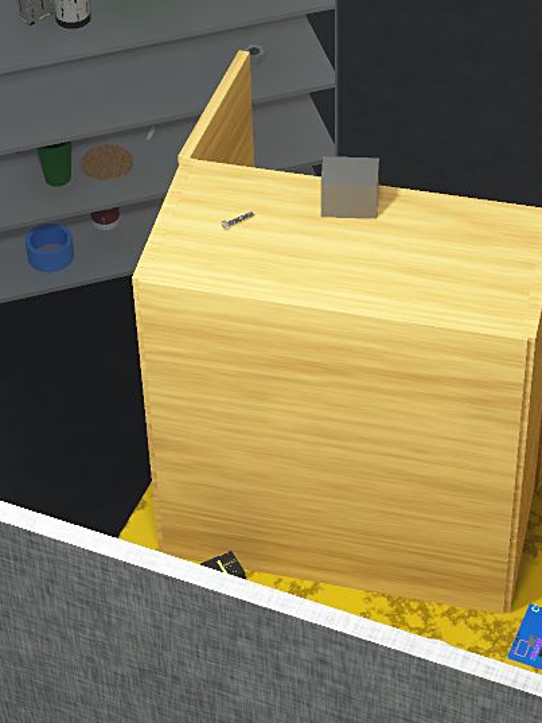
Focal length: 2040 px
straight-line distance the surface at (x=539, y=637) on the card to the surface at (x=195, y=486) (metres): 0.45
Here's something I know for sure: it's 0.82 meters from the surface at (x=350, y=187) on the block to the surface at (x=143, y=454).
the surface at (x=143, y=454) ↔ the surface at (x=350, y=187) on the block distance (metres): 0.82
